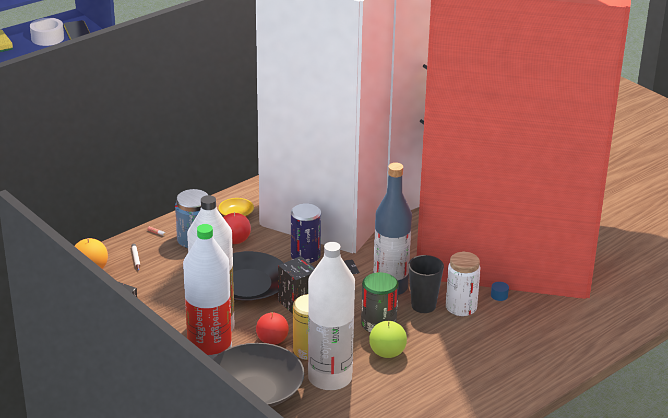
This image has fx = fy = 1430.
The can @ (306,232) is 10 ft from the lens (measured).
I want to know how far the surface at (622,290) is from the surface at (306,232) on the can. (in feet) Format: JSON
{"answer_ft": 2.2}
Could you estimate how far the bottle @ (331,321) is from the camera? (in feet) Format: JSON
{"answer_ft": 8.7}
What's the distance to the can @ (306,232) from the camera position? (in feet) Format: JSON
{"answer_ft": 10}
